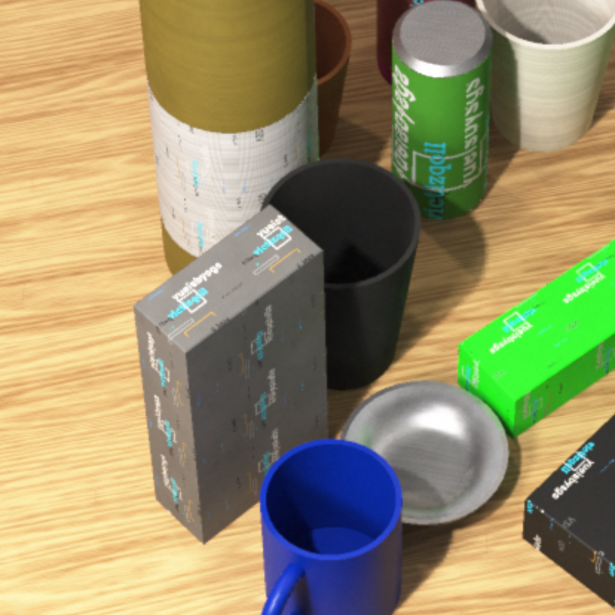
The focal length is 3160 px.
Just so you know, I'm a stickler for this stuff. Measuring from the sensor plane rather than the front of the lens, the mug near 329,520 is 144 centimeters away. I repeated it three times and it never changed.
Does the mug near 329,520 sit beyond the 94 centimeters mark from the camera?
Yes.
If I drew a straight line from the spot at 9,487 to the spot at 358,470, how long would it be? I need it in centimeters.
17
